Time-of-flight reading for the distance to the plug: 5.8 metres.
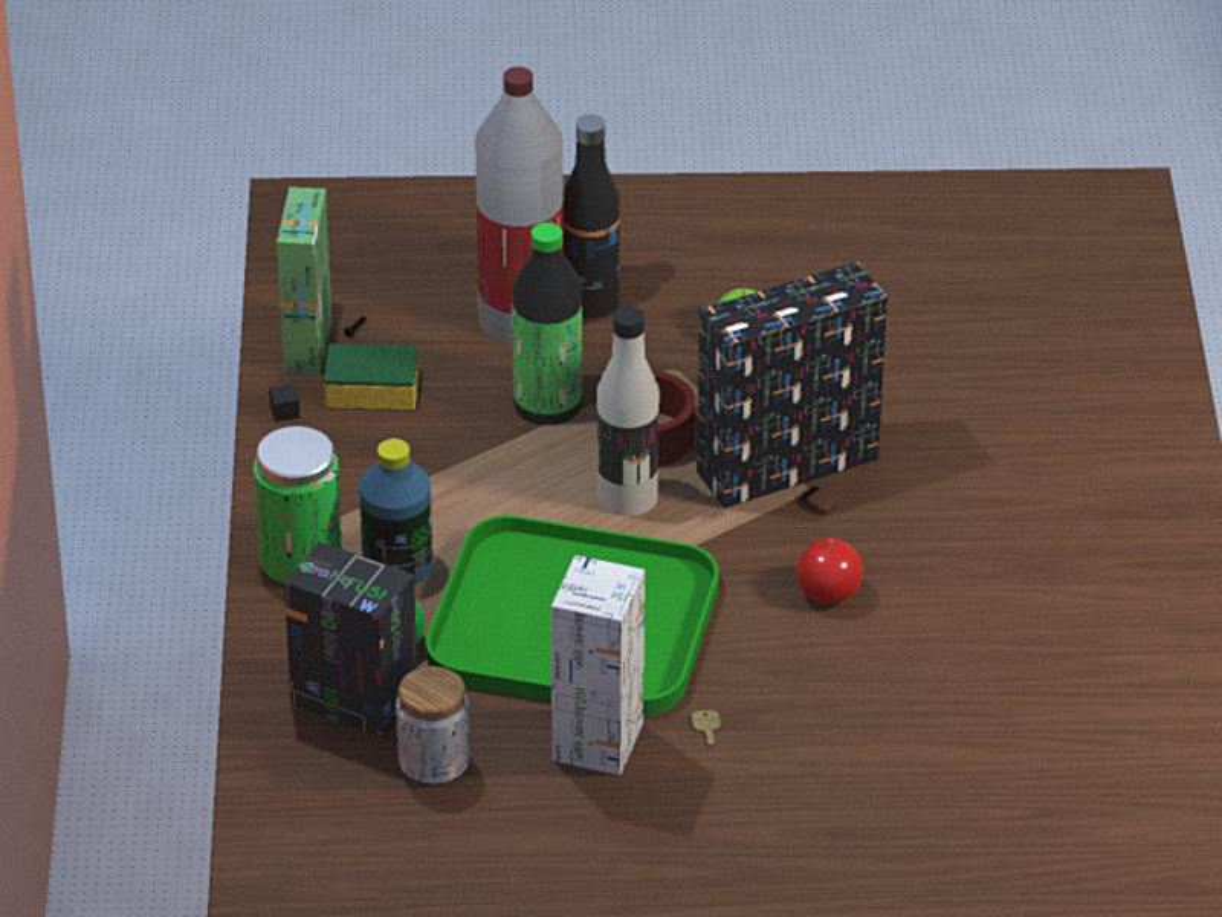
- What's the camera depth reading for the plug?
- 5.8 metres
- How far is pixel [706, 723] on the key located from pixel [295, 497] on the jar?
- 0.57 metres
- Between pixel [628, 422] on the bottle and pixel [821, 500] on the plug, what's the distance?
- 0.28 metres
